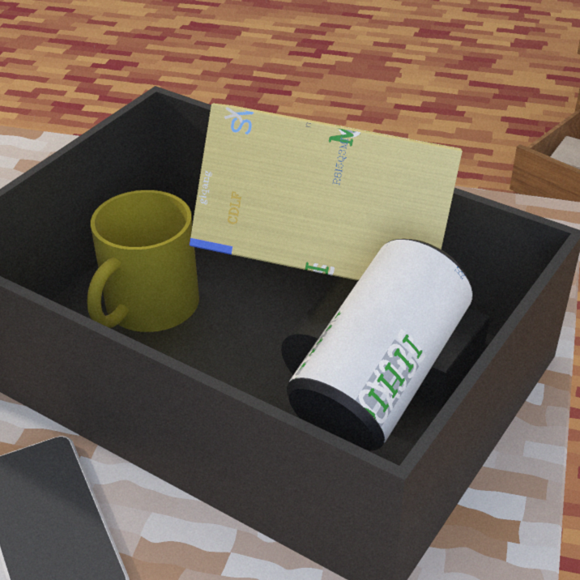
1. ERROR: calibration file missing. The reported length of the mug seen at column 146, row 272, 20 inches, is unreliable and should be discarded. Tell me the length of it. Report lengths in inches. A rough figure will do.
approximately 4 inches
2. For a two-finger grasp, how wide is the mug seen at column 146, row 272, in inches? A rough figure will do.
approximately 3 inches
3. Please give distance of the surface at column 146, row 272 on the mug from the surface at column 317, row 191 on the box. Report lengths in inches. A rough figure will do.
approximately 6 inches
